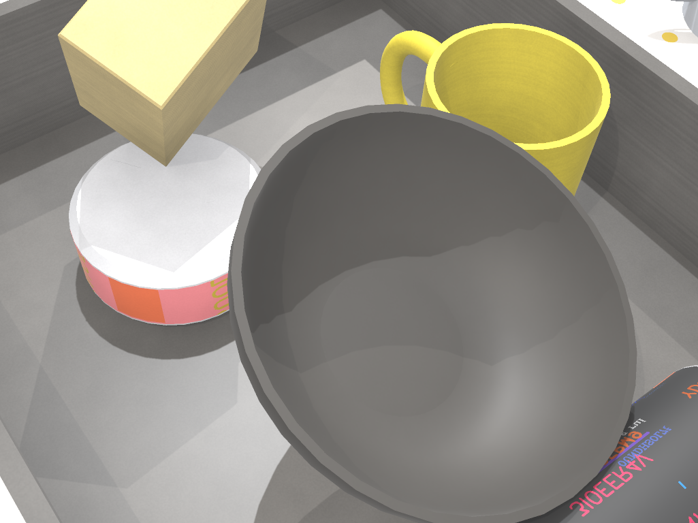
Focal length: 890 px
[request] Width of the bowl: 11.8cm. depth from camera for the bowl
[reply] ~27.4cm
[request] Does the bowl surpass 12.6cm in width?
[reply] nope
